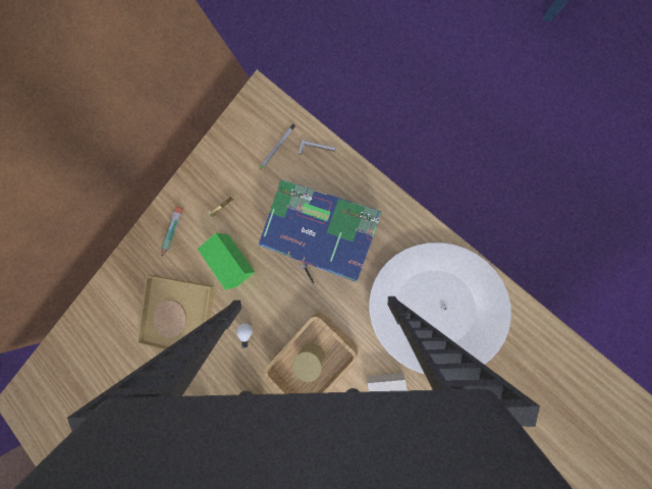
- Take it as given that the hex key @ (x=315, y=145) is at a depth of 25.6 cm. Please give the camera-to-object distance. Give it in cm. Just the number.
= 25.6
